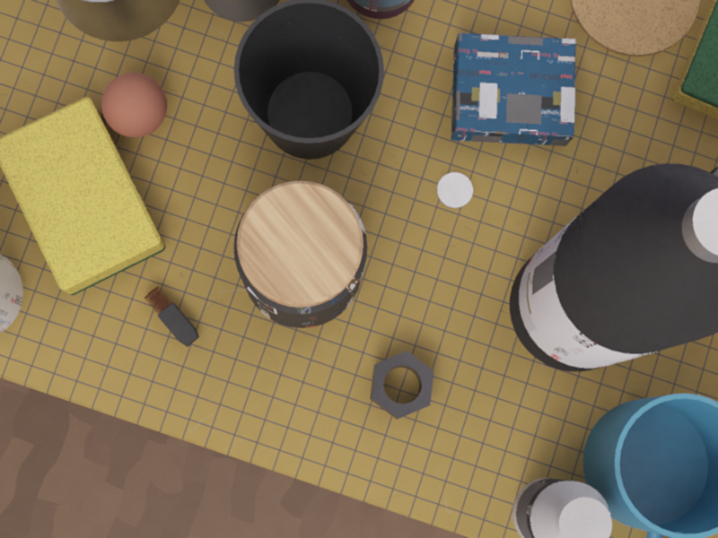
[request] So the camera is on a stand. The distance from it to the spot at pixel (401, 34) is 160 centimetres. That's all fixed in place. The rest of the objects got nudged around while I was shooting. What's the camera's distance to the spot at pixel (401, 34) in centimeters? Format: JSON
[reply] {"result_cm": 160}
